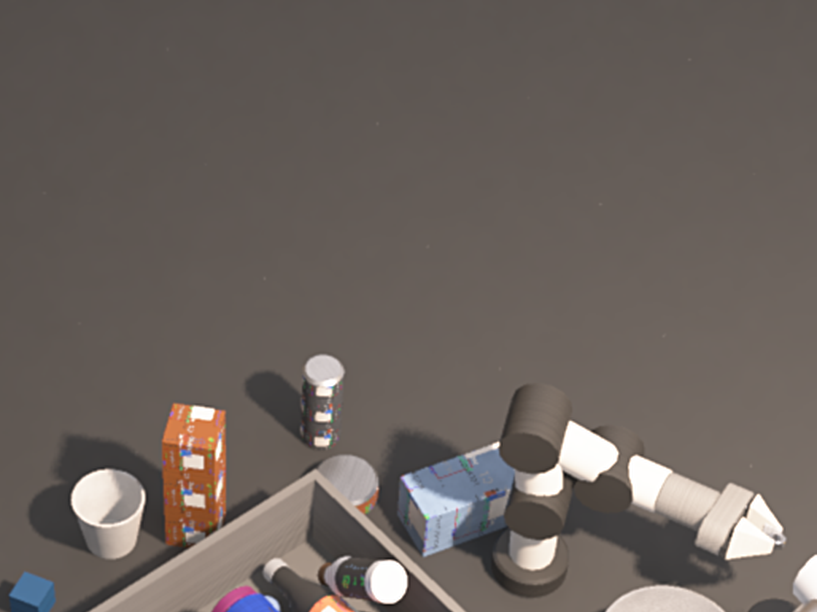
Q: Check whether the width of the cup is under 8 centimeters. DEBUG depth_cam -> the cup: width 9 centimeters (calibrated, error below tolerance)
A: No.
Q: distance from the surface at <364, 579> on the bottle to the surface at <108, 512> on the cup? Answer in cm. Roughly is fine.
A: I get 46 centimeters.
